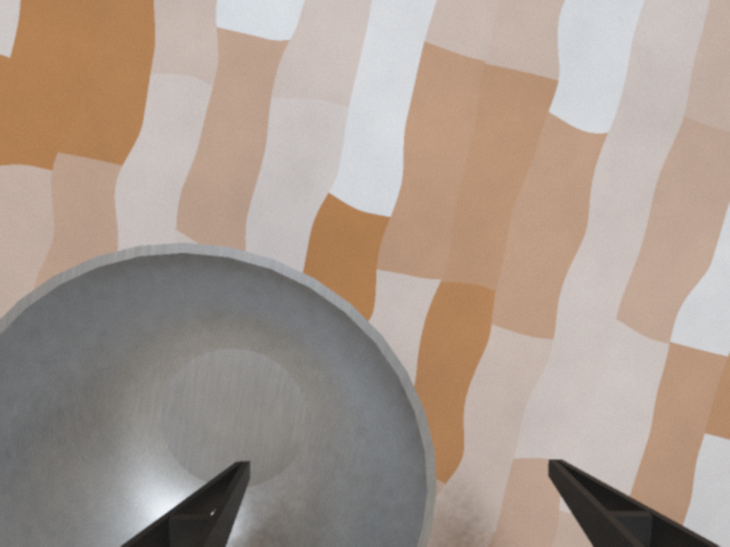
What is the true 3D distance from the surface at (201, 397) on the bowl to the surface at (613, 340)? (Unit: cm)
17.3
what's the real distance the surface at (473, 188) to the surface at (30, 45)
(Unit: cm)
18.2
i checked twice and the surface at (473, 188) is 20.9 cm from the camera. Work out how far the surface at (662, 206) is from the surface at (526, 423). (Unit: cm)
11.5
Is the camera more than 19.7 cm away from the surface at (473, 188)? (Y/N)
Y
